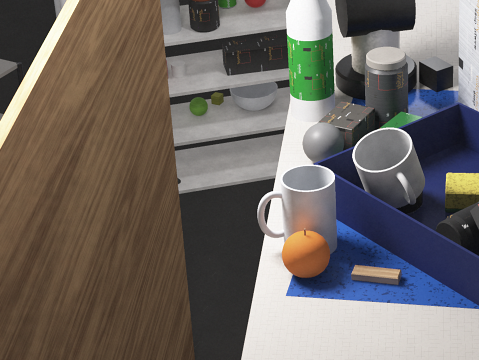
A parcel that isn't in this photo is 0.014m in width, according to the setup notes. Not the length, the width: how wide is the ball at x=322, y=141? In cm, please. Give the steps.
Depth ≈ 236.2 cm
Endpoints: (303, 148), (341, 132)
Size in the image = √((341 − 303)² + (148 − 132)²) = 41 px
Focal length ≈ 1490 px
Real size = depth × size in the image ÷ focal length = 236.2 × 41 ÷ 1490 = 6.5 cm
